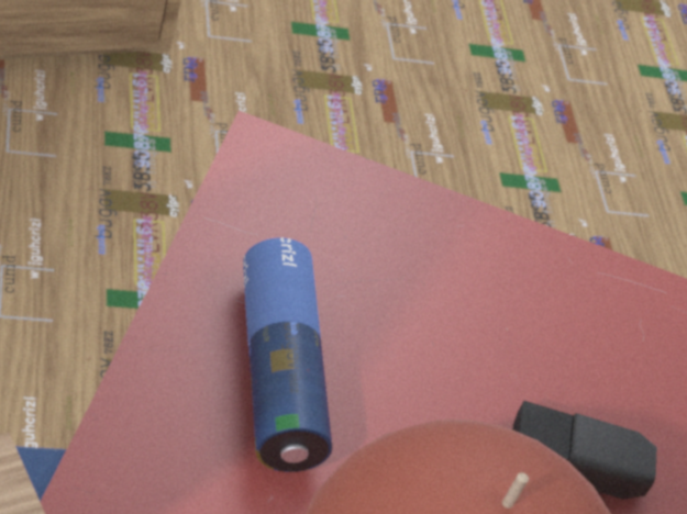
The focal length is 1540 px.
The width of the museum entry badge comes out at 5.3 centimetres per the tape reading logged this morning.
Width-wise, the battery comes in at 2 centimetres.
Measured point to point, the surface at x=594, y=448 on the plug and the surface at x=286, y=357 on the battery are 9.3 centimetres apart.
